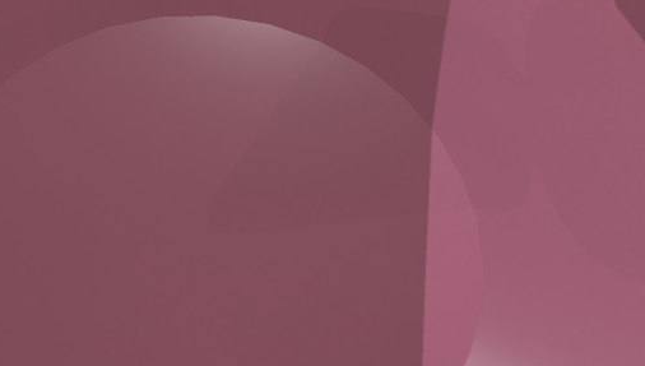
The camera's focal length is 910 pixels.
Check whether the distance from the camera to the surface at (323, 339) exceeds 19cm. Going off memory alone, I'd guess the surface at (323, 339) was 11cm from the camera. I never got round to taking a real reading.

no

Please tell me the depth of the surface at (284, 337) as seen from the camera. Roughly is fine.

around 13cm

